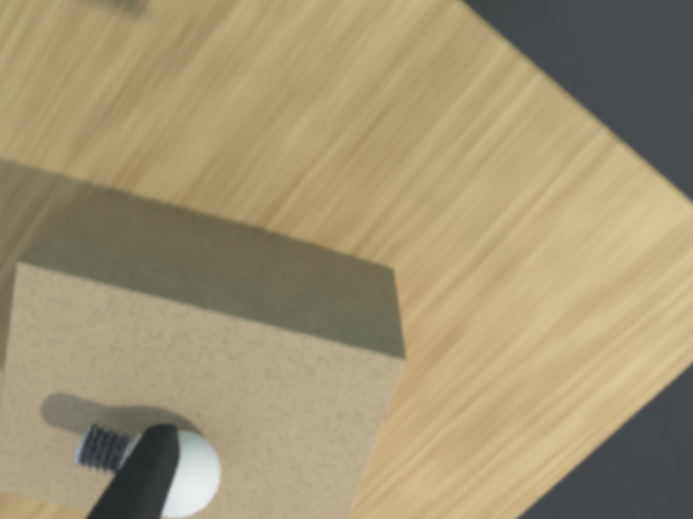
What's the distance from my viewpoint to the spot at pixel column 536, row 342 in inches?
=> 14 inches
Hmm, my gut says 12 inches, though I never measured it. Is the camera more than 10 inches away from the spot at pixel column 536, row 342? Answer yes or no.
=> yes
